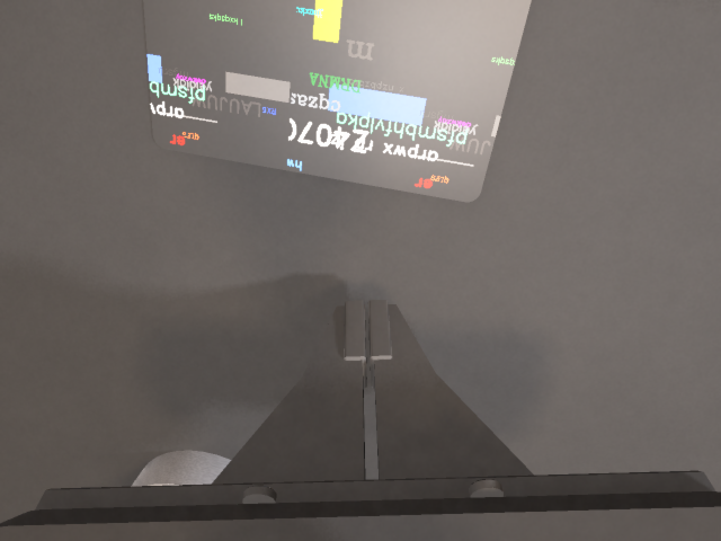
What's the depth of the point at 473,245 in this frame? about 12 cm
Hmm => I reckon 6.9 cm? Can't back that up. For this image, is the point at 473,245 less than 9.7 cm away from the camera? no
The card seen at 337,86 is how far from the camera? about 10.8 cm
